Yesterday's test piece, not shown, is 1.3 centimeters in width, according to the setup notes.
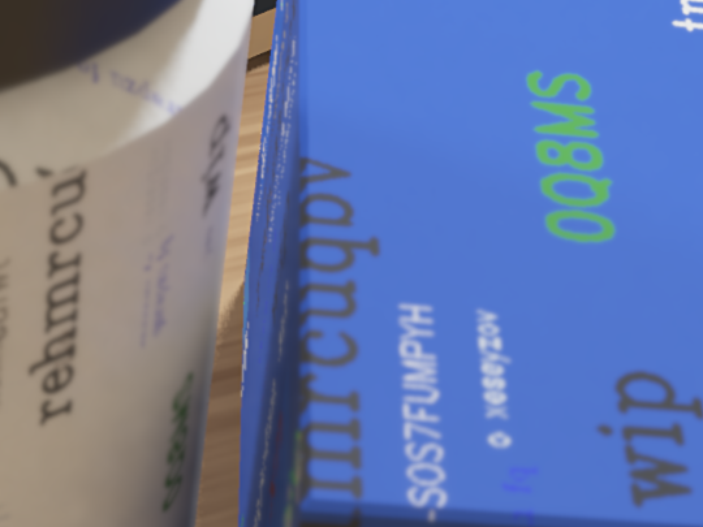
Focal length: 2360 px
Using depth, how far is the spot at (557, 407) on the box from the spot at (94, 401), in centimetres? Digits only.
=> 4.2
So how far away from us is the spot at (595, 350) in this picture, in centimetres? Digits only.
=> 22.4
